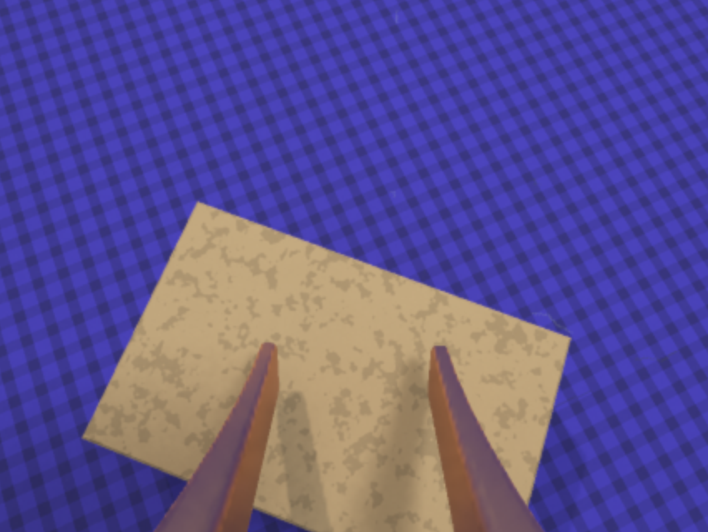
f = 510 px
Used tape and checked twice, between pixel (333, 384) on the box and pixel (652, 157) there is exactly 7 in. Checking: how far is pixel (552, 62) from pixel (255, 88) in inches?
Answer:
5.4 in
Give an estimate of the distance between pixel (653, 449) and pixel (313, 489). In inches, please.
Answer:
5.4 in
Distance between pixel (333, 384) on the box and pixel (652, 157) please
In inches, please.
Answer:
7 in
